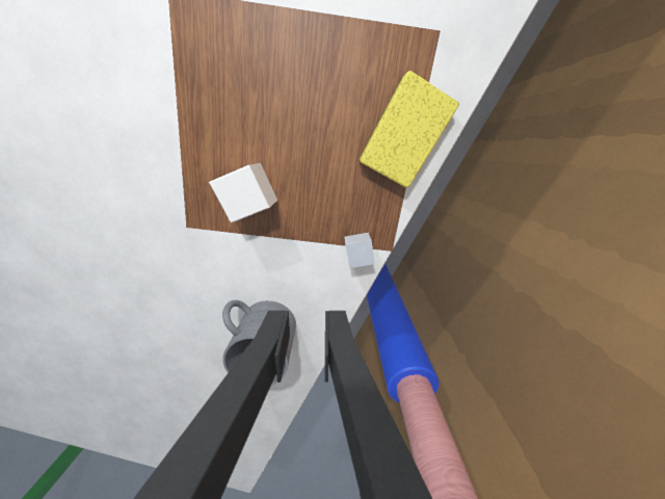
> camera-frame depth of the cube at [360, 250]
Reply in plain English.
I'd say 35.2 cm.
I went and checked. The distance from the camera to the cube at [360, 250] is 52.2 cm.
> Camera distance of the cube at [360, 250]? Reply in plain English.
You said it's 52.2 cm.
